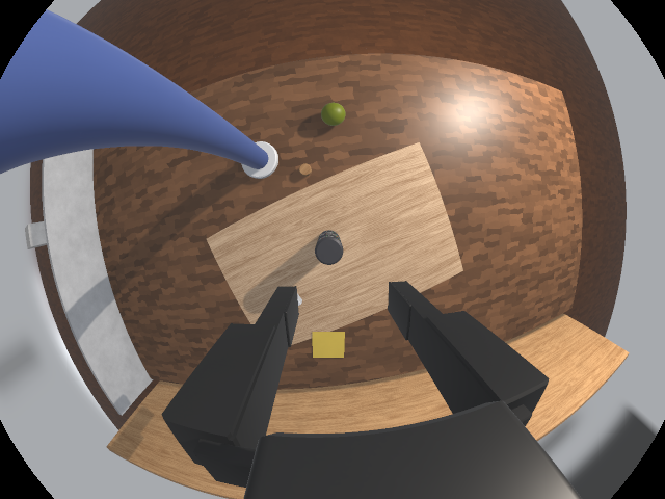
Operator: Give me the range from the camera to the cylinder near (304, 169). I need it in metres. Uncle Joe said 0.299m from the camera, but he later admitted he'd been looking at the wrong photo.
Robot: 0.506m
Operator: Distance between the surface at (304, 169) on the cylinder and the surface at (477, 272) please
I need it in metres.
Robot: 0.548m
